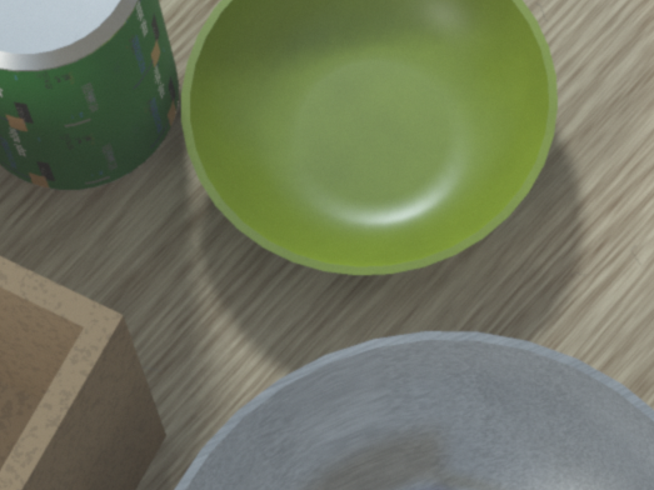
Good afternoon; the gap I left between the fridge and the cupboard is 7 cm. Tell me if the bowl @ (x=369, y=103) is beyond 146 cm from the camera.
no
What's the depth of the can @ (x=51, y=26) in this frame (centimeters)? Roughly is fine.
102 cm
